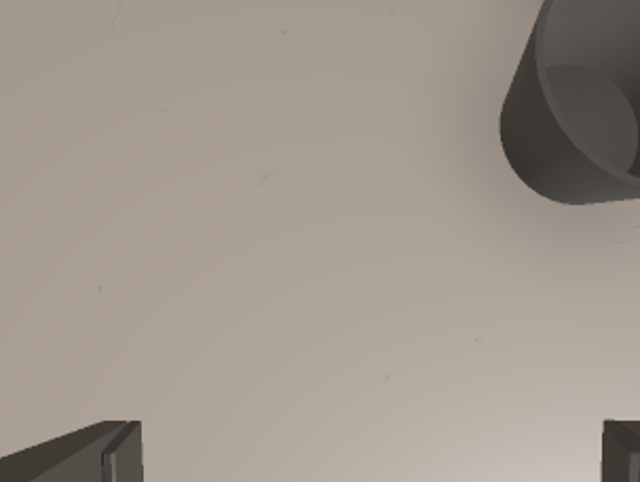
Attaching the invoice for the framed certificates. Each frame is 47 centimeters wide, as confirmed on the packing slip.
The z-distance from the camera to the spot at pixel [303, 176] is 31.2 centimeters.
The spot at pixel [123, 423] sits 15.9 centimeters from the camera.
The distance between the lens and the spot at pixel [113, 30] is 31.5 centimeters.
